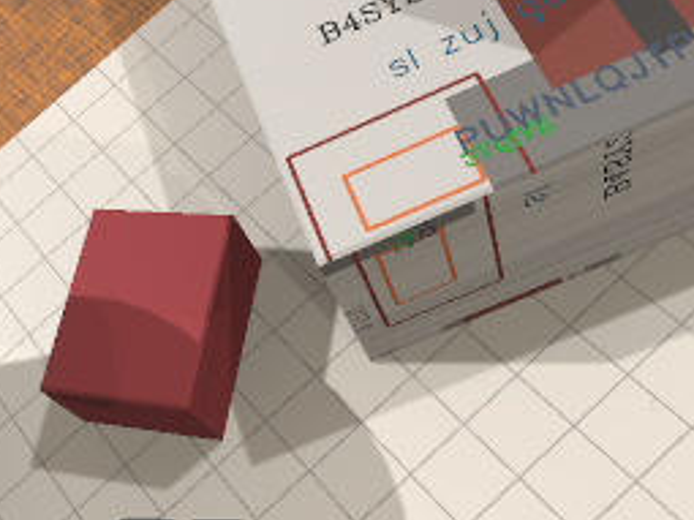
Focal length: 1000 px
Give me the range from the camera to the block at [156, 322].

Approximately 0.221 m.

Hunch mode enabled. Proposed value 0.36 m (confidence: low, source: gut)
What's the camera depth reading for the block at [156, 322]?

Approximately 0.221 m.

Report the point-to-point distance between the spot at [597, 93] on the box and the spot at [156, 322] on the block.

Approximately 0.103 m.

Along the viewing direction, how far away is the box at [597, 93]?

Approximately 0.19 m.

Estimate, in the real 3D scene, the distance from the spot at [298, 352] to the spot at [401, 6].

Approximately 0.083 m.

